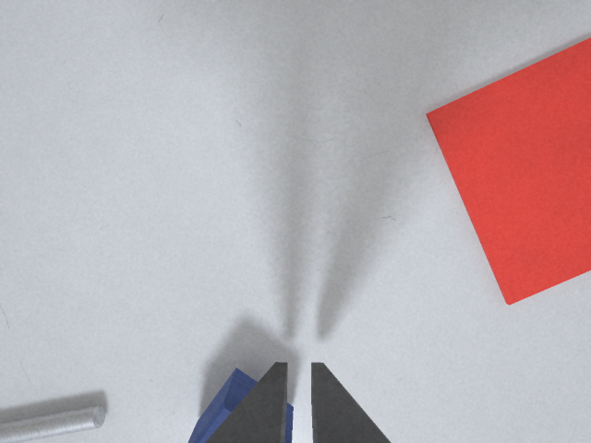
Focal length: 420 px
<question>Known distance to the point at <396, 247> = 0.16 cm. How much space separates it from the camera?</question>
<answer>About 0.156 metres, going by the photo. Is 0.16 cm a typo?</answer>
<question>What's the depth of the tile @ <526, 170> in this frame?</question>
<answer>0.149 metres</answer>
